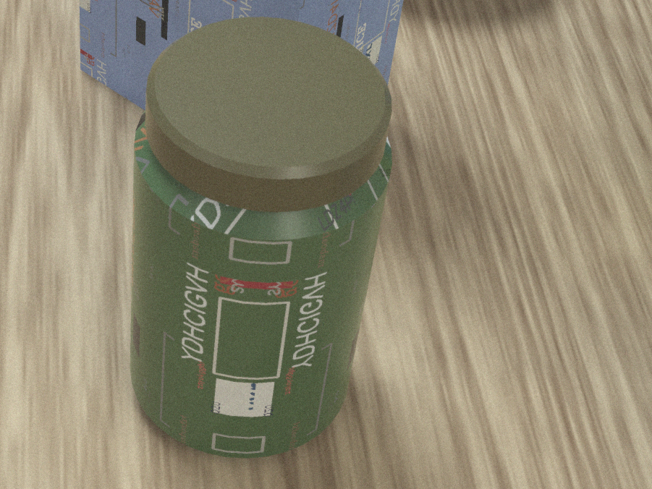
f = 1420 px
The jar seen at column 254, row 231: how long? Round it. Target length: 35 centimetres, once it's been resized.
13 centimetres

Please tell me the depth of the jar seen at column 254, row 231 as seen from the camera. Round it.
35 centimetres

